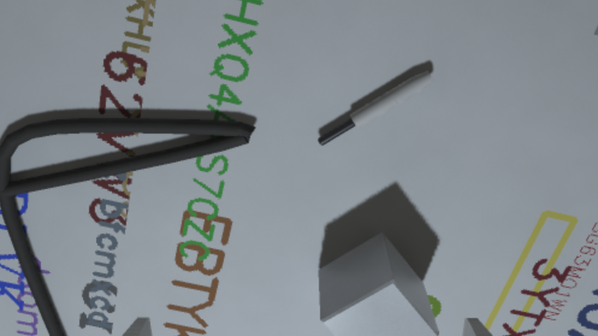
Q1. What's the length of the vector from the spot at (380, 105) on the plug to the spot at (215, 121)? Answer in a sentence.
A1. The vector from the spot at (380, 105) on the plug to the spot at (215, 121) has a length of 7 centimetres.

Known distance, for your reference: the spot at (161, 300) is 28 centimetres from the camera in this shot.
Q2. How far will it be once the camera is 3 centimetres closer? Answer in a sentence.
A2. Going by the figure you gave, it's 25 centimetres.

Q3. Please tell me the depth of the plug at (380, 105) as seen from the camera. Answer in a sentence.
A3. The plug at (380, 105) is at a depth of 22 centimetres.

